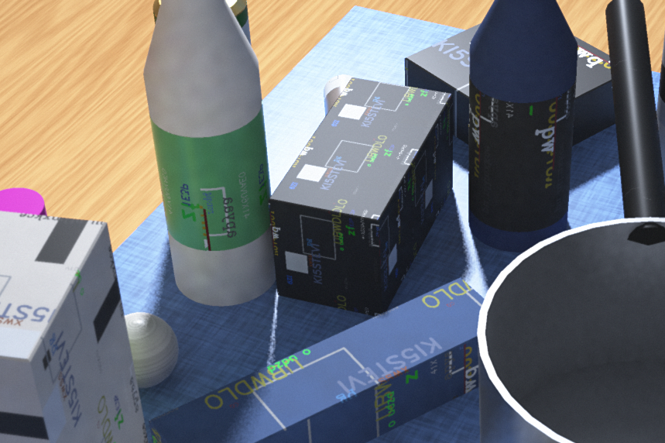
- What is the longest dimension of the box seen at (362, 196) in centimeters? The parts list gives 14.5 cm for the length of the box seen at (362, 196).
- 14.5 cm
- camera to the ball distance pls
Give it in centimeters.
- 77.9 cm
